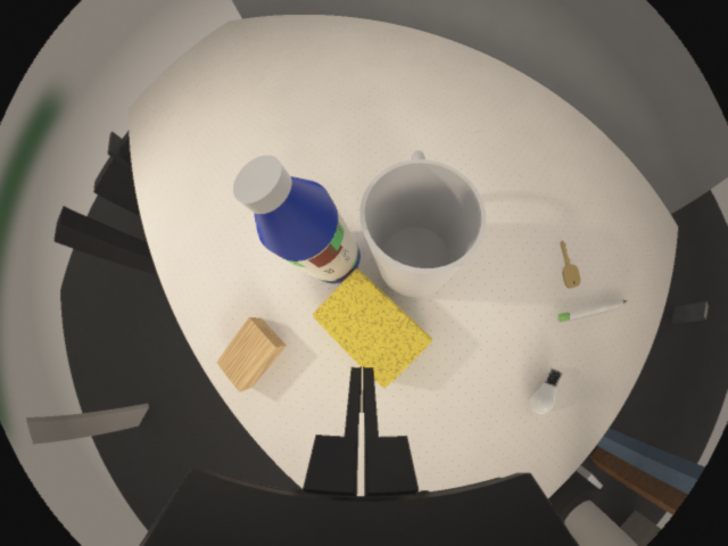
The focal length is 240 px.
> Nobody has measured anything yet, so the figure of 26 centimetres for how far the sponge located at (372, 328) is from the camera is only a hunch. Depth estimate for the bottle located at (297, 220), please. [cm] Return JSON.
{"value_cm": 13.4}
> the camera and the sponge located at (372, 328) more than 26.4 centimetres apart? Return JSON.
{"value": false}
